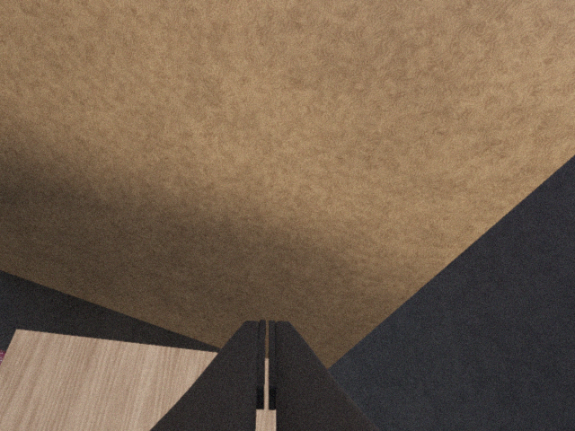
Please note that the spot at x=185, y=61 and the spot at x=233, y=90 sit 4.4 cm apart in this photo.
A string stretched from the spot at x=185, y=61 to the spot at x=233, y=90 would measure 4.4 cm.
